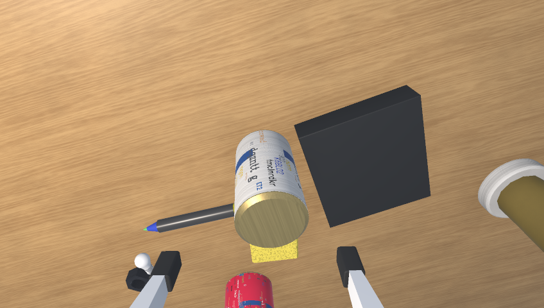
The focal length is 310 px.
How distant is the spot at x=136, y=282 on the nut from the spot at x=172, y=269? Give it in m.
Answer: A straight line from the spot at x=136, y=282 on the nut to the spot at x=172, y=269 would be 0.372 m long.
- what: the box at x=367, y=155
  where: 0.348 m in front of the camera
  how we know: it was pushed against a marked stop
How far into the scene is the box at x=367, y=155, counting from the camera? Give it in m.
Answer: In camera coordinates, the box at x=367, y=155 has a depth of 0.348 m.
